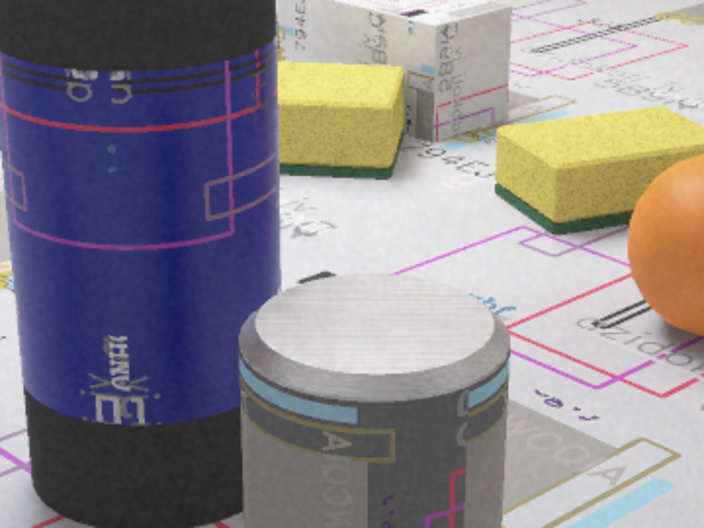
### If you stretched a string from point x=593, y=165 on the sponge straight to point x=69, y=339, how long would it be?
333 millimetres

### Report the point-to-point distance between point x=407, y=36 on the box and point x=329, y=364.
538 millimetres

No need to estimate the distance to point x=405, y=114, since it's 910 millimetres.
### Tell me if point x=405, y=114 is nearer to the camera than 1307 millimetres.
Yep

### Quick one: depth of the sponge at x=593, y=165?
770 millimetres

